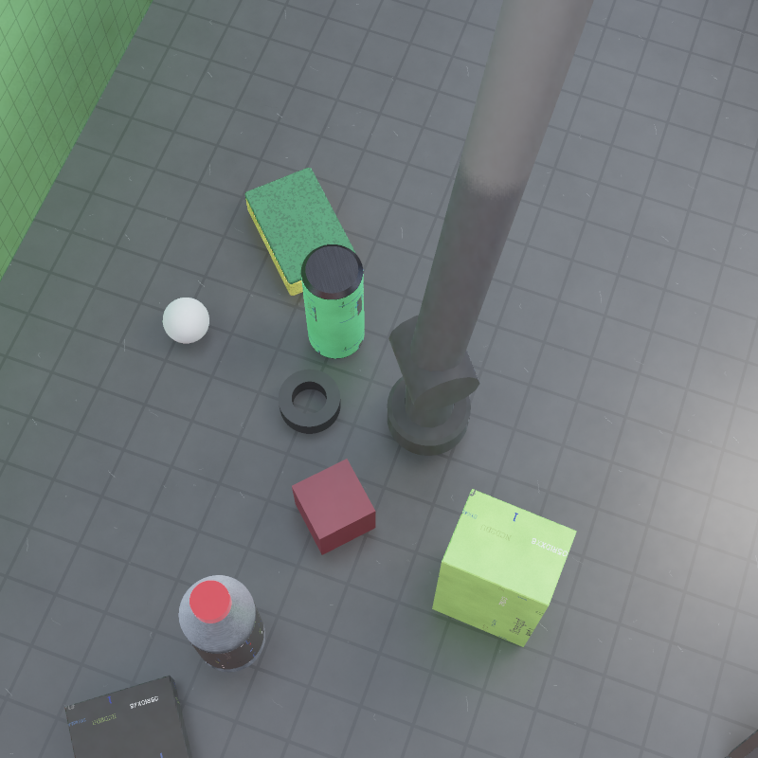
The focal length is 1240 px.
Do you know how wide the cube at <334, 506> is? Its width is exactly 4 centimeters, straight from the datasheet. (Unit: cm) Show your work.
Physical span ≈ 4.0 cm (your figure)
No estimate is needed, so the answer is 4.0 cm.
